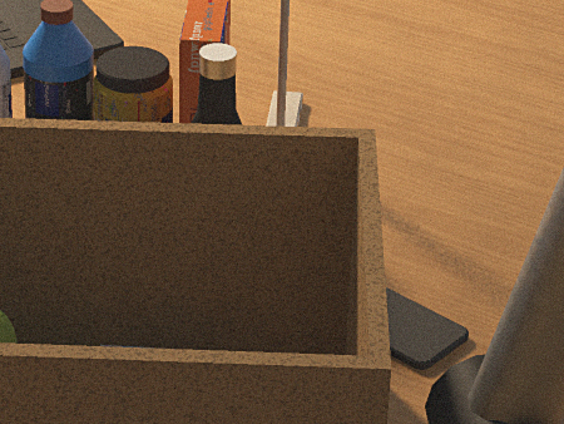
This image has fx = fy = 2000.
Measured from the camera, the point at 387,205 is 1.85 metres away.
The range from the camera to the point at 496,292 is 1.74 metres.
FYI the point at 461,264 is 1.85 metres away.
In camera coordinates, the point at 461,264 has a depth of 1.85 metres.
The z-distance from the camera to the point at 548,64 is 2.18 metres.
